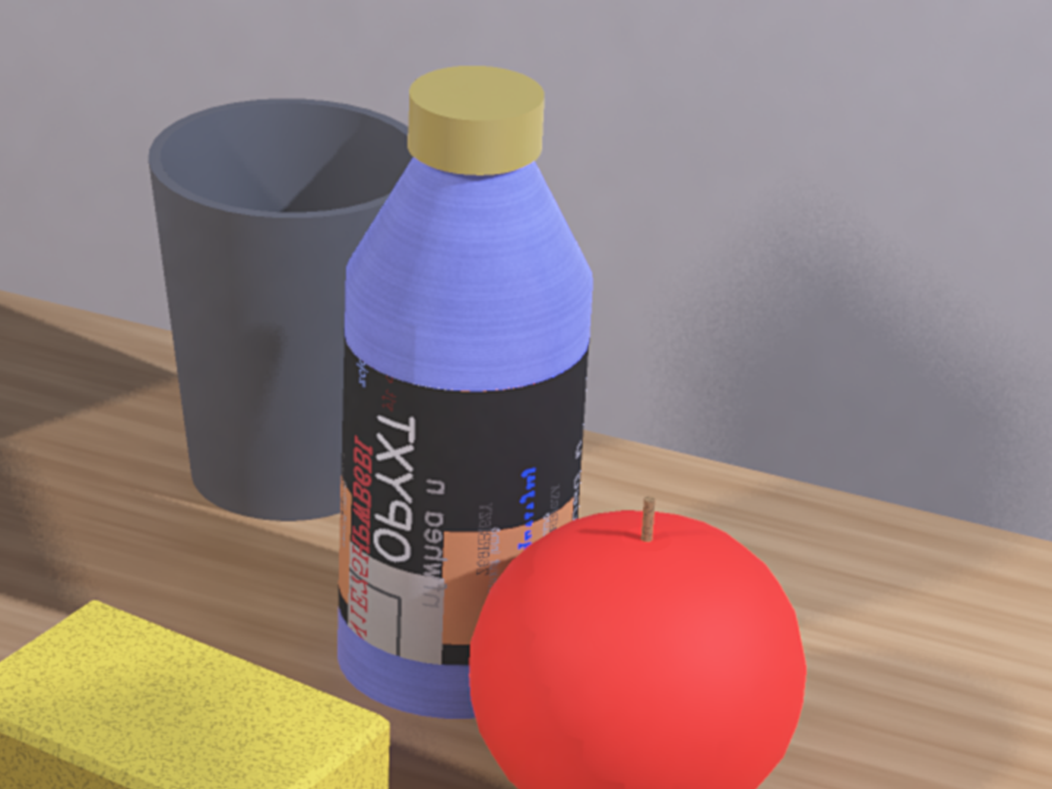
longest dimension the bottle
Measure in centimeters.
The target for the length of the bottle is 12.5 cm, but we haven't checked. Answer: 15.4 cm
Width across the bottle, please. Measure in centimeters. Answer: 5.5 cm
